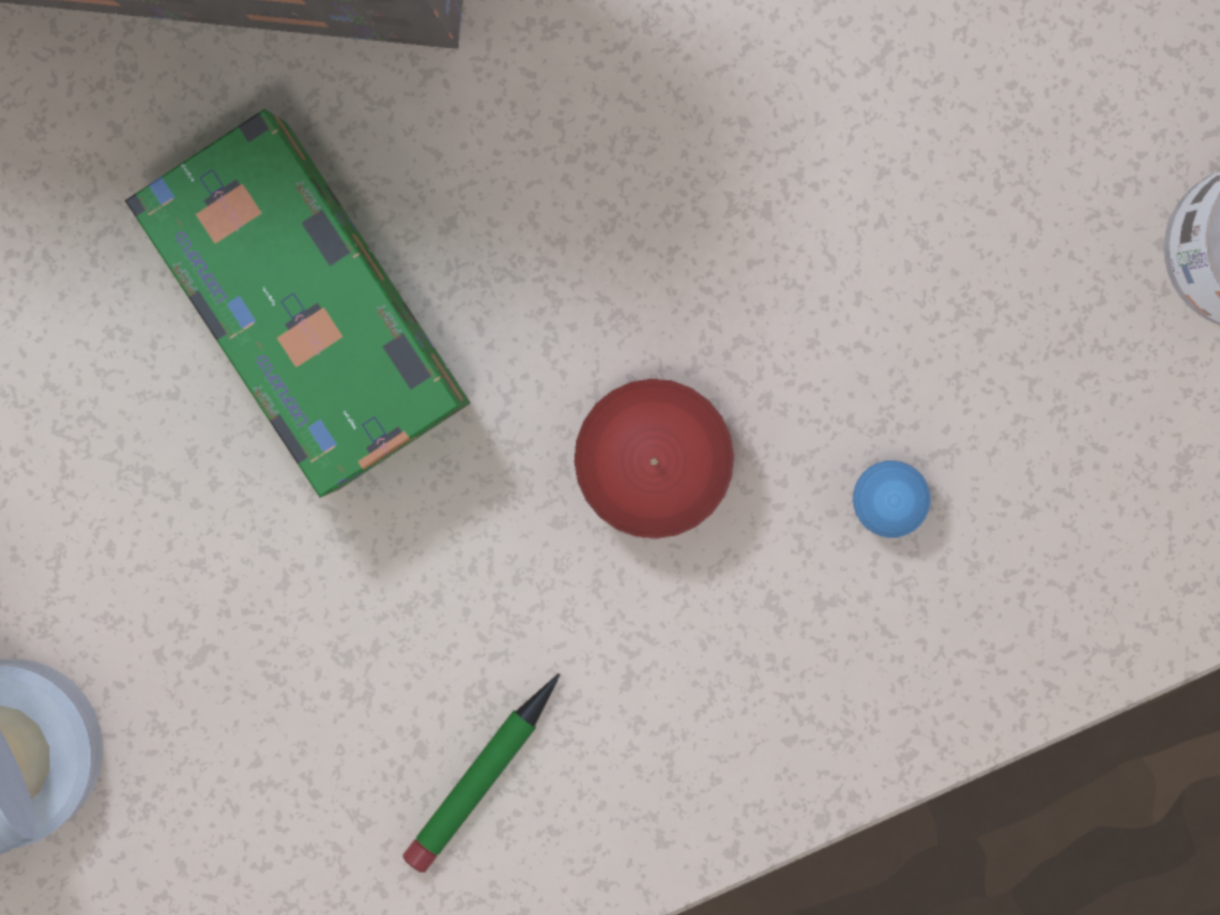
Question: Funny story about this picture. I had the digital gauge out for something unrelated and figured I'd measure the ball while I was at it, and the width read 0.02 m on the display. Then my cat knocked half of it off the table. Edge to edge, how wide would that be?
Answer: 0.02 m wide.

